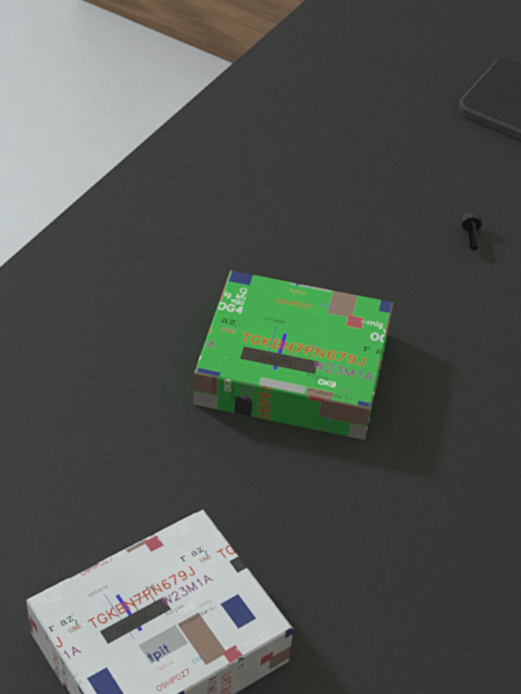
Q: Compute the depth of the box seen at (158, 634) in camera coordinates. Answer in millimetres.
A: Estimated at 538 mm.
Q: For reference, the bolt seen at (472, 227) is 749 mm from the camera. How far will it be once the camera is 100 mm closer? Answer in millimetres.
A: It works out to 649 mm.
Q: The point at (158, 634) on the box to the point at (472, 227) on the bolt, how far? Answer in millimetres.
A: Straight line: 328 mm.
